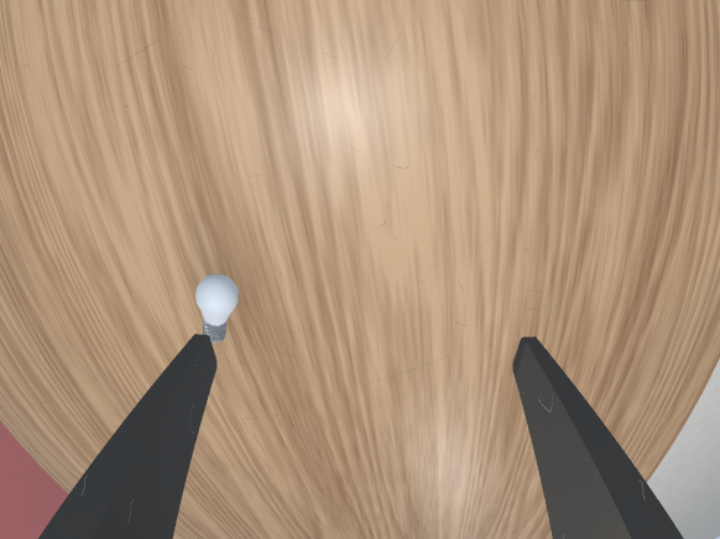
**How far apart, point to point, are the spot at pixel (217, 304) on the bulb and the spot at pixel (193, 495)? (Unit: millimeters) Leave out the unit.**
295

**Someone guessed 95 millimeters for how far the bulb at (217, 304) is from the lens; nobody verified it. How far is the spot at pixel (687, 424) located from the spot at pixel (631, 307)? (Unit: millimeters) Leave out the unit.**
1817

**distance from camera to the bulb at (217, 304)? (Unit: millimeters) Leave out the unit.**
194

